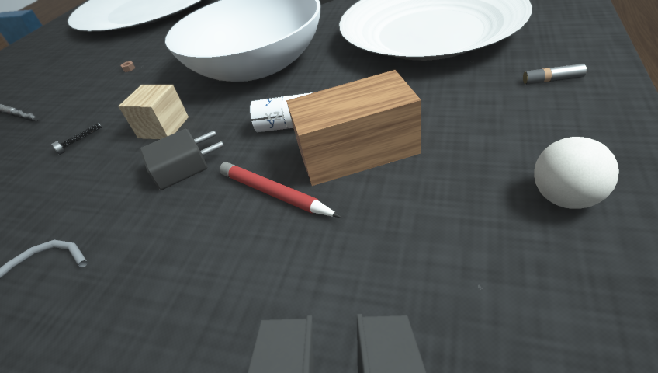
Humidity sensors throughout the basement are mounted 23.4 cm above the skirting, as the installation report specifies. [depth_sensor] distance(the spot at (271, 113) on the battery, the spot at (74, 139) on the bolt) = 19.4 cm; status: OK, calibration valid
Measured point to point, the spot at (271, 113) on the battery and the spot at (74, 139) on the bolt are 19.4 cm apart.
